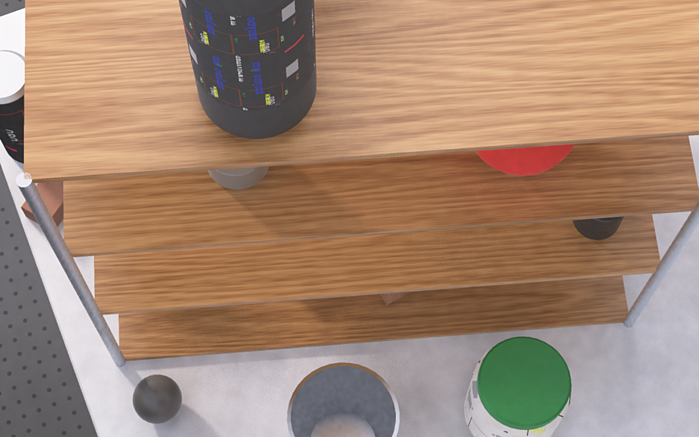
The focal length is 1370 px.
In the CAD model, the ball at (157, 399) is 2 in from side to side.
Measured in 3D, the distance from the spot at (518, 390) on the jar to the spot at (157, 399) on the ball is 14.9 in.
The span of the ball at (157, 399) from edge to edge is 2 in.
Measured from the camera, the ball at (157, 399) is 56.6 in away.
